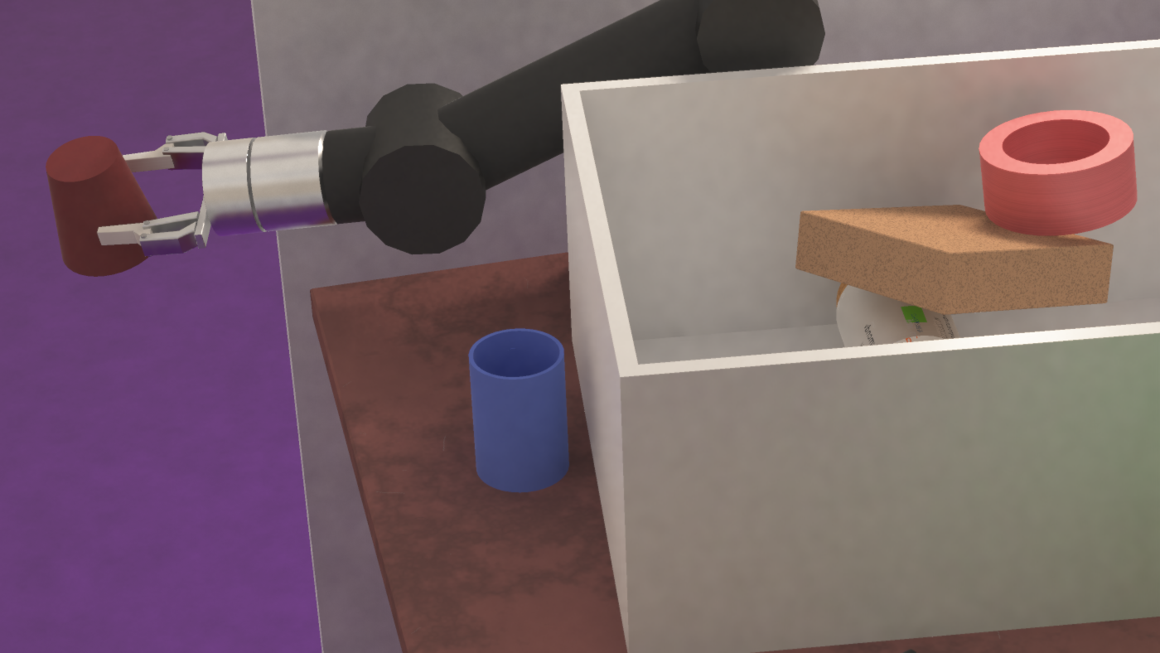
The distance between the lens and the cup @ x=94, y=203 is 2.1 metres.
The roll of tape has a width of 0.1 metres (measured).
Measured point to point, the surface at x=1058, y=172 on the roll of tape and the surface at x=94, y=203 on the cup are 0.7 metres apart.
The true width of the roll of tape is 0.1 metres.
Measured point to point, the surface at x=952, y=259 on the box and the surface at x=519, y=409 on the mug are 0.3 metres apart.
